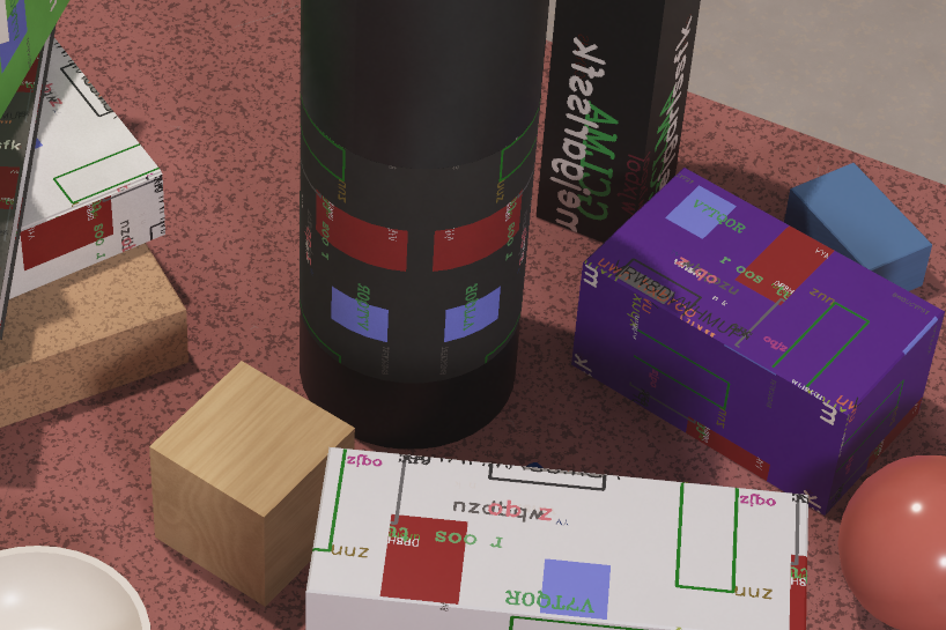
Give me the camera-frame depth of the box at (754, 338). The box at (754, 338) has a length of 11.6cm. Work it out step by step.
True size = 11.6 cm (from the question)
Edges: (602, 245), (906, 426)
Size in pixels = √((906 − 602)² + (426 − 245)²) = 354 px
Focal length ≈ 2820 px
Distance = focal length × true size / size in pixels = 2820 × 11.6 / 354 = 92.4 cm
